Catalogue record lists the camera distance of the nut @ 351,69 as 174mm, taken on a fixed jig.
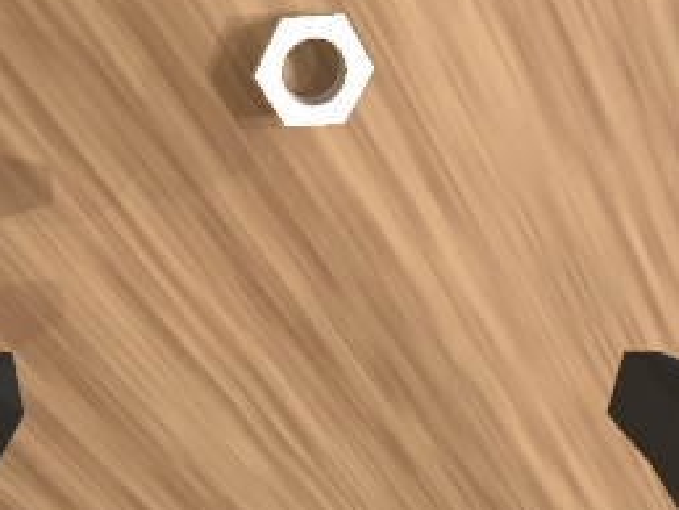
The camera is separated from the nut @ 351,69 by 174mm.
